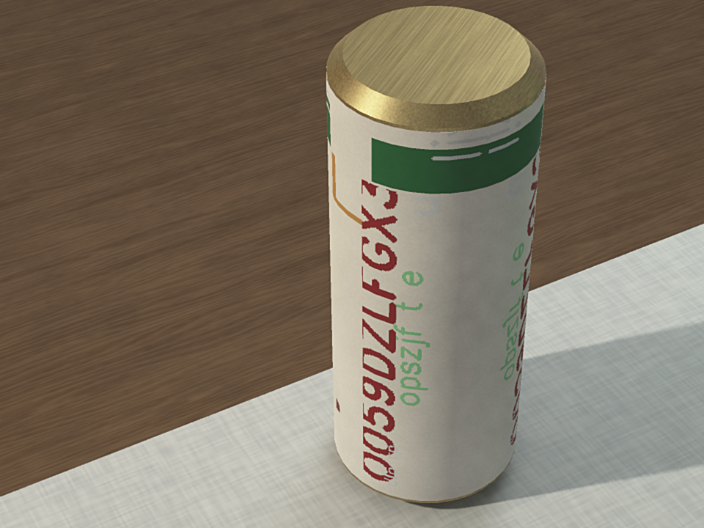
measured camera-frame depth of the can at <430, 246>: 37 centimeters
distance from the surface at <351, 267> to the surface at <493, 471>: 8 centimeters
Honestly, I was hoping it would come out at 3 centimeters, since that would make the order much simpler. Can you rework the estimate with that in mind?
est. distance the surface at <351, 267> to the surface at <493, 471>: 8 centimeters
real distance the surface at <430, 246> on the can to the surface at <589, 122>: 187 centimeters
